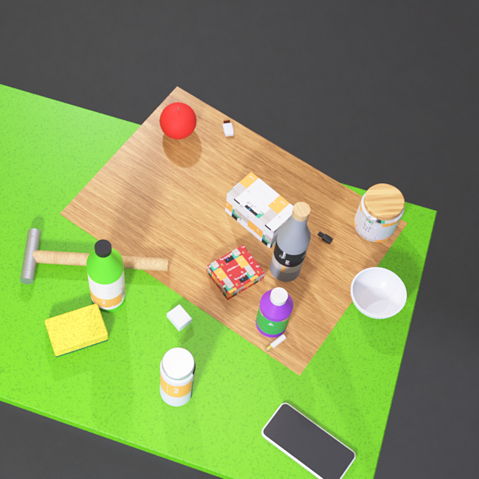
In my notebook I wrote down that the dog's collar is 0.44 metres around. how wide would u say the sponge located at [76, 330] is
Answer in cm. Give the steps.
Depth ≈ 169.9 cm
Edge pixels: (70, 312), (82, 348)
Size in the image = √((82 − 70)² + (348 − 312)²) = 38 px
Focal length ≈ 910 px
Real size = depth × size in the image / focal length = 169.9 × 38 / 910 = 7.1 cm
